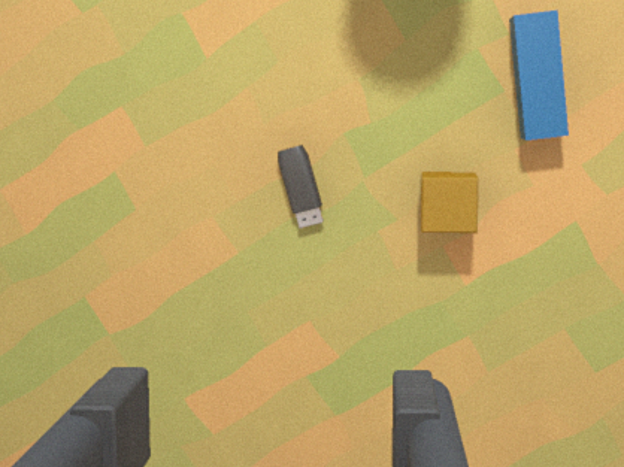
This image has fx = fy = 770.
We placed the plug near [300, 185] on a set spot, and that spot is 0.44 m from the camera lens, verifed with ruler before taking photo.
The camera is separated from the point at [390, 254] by 0.45 m.
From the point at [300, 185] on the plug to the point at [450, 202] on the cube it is 0.087 m.
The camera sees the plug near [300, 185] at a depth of 0.44 m.
